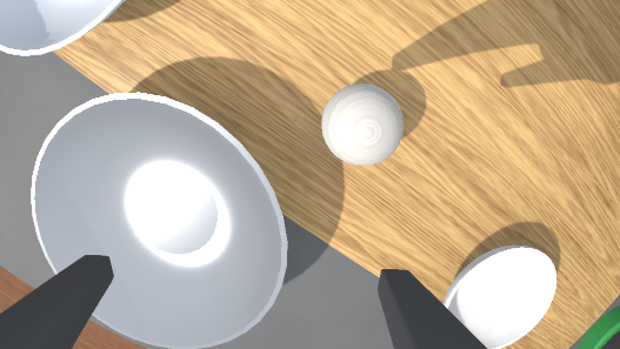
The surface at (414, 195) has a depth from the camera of 8.7 in.
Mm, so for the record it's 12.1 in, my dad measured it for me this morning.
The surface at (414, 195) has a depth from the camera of 12.1 in.
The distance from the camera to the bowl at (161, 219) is 12.2 in.
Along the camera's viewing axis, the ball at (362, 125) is 9.1 in out.
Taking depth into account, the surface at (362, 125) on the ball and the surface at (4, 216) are 16.4 in apart.
